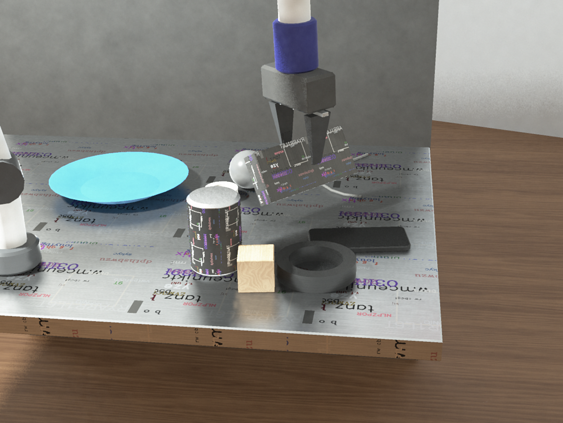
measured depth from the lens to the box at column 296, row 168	129.1 cm
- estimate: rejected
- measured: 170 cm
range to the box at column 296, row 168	170 cm
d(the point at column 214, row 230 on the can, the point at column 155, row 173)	55.8 cm
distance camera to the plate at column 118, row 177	197.7 cm
